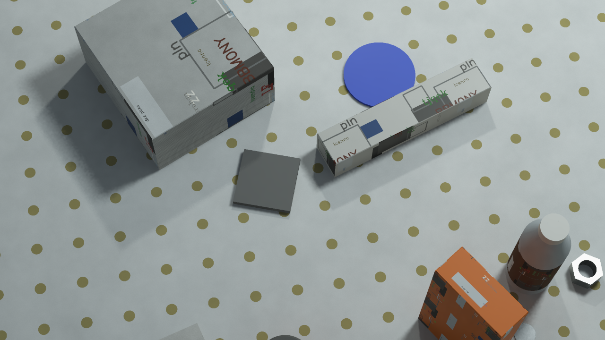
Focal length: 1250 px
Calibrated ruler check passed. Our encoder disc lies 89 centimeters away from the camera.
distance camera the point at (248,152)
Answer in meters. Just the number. 1.46
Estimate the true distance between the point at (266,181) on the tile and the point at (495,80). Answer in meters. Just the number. 0.31
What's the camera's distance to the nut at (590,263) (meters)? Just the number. 1.41
